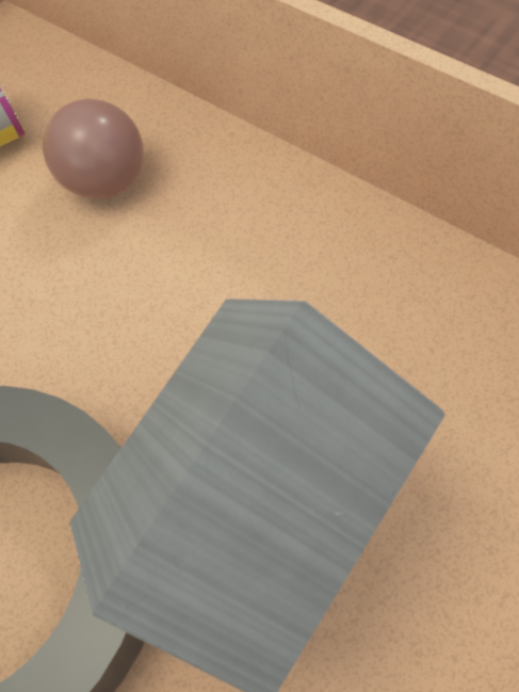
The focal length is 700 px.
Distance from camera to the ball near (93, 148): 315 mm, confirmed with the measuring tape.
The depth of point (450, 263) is 317 mm.
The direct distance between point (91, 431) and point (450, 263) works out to 174 mm.
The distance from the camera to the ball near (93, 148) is 315 mm.
